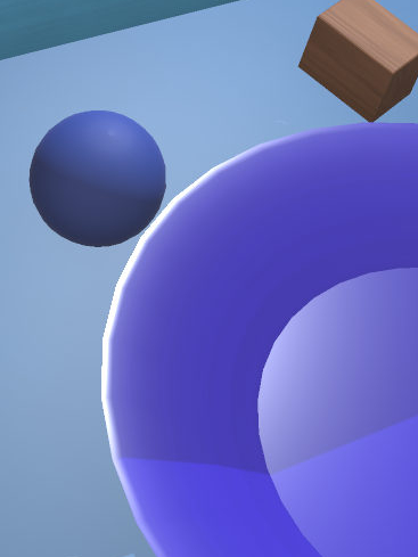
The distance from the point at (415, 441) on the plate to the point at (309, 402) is 3.2 centimeters.
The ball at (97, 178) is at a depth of 52.8 centimeters.
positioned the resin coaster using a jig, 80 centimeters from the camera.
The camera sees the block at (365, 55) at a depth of 60.3 centimeters.
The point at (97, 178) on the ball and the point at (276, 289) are 6.6 centimeters apart.
